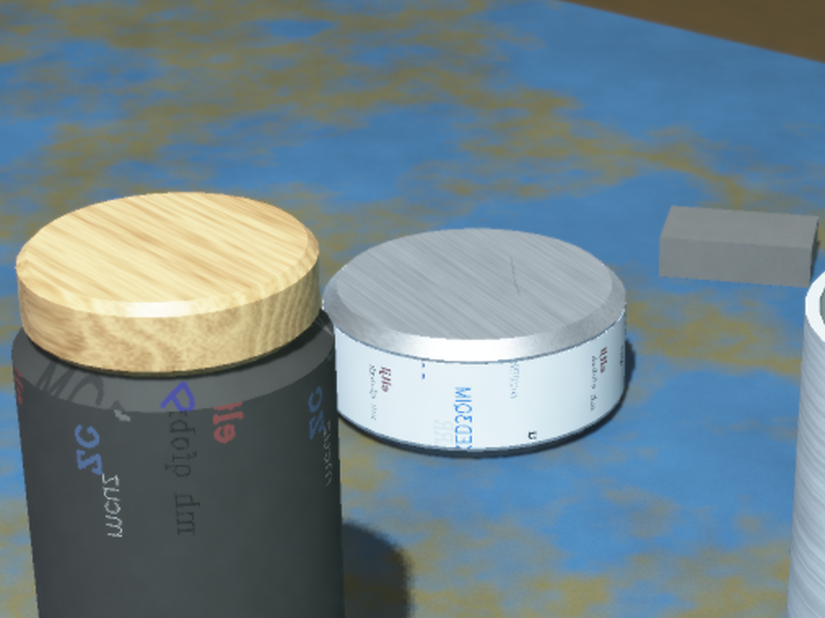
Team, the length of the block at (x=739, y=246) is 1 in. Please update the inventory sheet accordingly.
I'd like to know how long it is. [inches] 1
